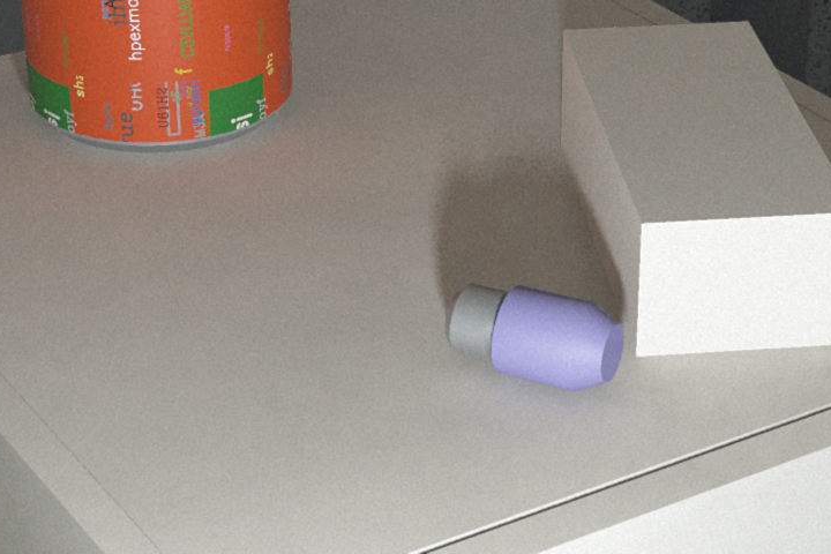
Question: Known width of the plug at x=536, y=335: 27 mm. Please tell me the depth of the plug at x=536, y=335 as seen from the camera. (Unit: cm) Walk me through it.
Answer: Actual size ~ 2.7 cm (as stated)
Edge pixels: (524, 377), (544, 290)
Size in pixels = sqrt((544 - 524)**2 + (377 - 290)**2) = 89 px
Focal length ~ 2460 px
Distance = focal length * actual size / size in pixels = 2460 * 2.7 / 89 = 74.6 cm
